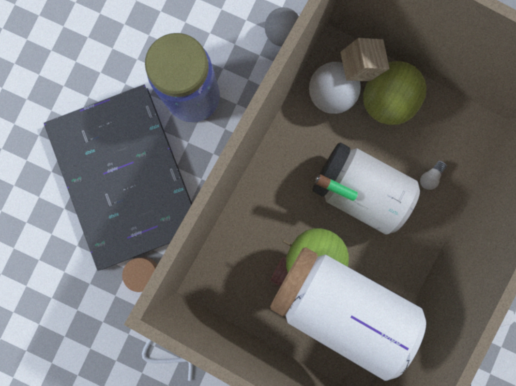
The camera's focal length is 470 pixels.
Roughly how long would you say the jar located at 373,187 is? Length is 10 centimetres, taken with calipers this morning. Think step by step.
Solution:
Physical size ≈ 10.0 cm, as given
There's nothing to calculate: the length is 10.0 cm.
